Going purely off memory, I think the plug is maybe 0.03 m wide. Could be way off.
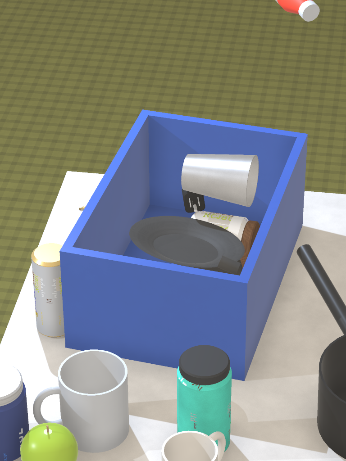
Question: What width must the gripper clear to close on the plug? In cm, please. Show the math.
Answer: Distance ≈ 221.2 cm
Opposite edges: (184, 201), (204, 198)
Span in pixels = √((204 − 184)² + (201 − 198)²) = 20 px
Focal length ≈ 1490 px
Physical span = distance × span in pixels / focal length = 221.2 × 20 / 1490 = 3.0 cm
